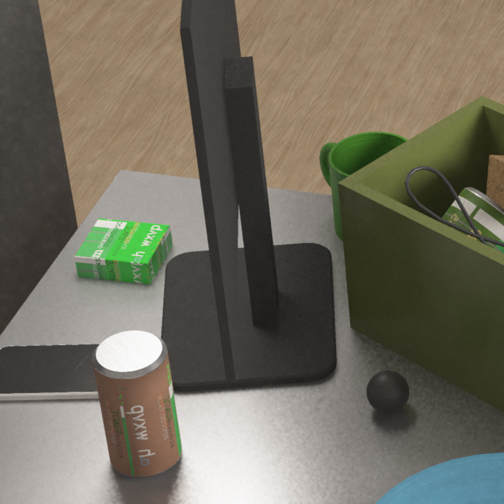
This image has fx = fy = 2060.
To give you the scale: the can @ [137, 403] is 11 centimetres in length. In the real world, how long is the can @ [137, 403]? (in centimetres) 11
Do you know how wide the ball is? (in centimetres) 3
